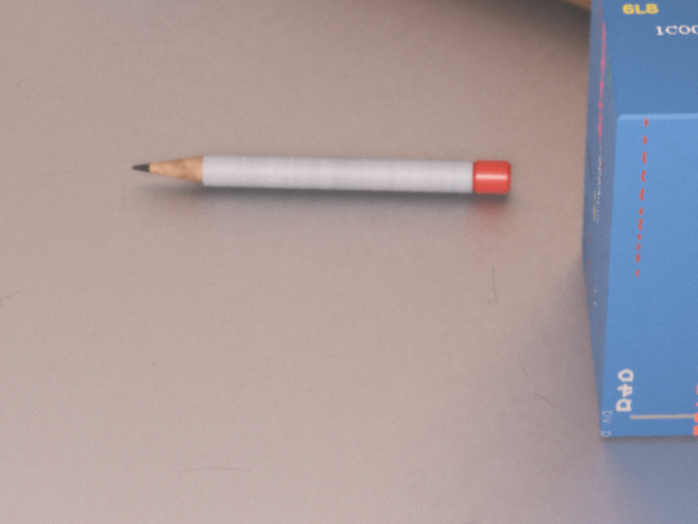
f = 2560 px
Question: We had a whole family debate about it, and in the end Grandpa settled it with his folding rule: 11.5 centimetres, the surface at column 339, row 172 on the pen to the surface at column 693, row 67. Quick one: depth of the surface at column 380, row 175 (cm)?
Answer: around 54.8 centimetres

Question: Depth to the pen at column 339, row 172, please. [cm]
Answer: around 54.8 centimetres

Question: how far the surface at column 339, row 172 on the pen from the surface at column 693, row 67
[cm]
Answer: 11.5 centimetres

